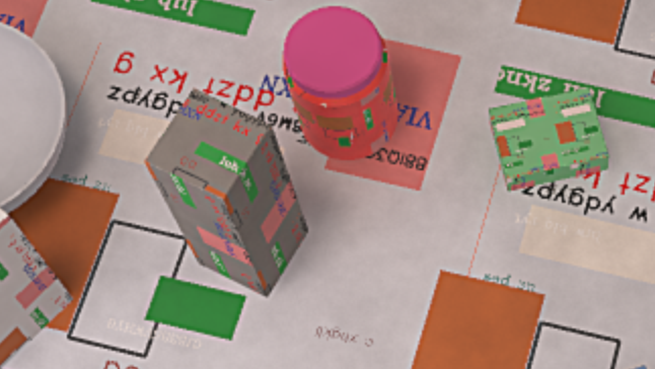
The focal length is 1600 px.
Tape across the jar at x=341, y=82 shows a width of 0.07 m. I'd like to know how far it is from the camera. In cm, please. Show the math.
Real span = 7.0 cm, as given
Edges: (290, 93), (389, 73)
Span in pixels = sqrt((389 - 290)**2 + (93 - 73)**2) = 101 px
Depth = focal length * real span / span in pixels = 1600 * 7.0 / 101 = 110.9 cm
